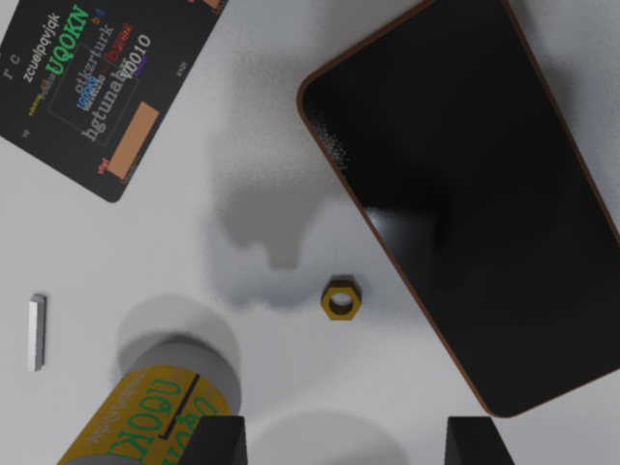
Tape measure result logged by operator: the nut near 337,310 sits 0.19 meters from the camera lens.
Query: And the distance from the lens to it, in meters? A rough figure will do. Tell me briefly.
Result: The scene depth at the nut near 337,310 is 0.19 meters.
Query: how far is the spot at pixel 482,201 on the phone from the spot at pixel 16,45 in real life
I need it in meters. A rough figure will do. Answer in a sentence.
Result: Between the spot at pixel 482,201 on the phone and the spot at pixel 16,45, the distance is 0.16 meters.
